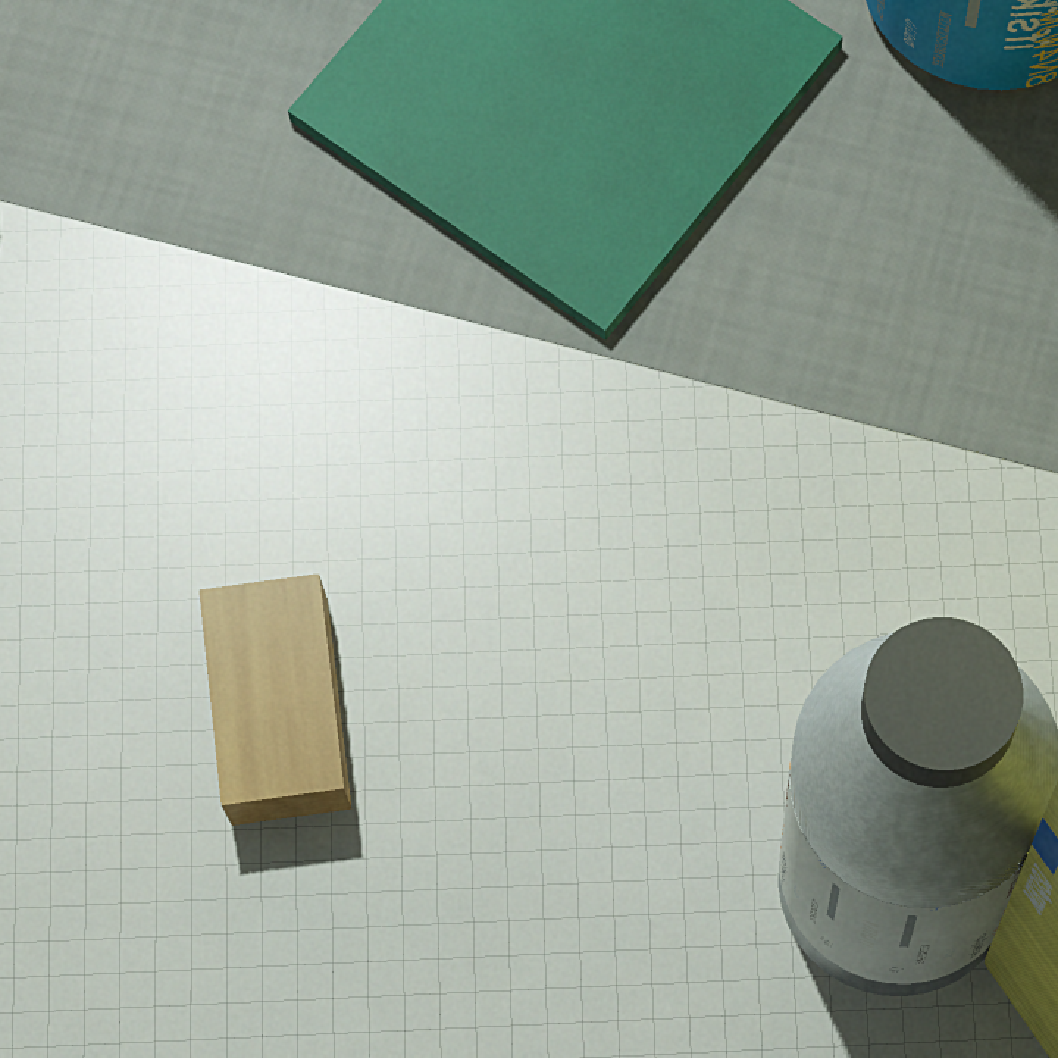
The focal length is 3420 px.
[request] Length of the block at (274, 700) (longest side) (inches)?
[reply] approx. 2.2 in
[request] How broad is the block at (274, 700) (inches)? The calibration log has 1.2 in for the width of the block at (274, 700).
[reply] 1.2 in
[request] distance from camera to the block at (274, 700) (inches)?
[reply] approx. 33 in
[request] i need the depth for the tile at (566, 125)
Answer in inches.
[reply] approx. 35.5 in
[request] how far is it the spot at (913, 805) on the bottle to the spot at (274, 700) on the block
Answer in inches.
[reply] approx. 7.8 in
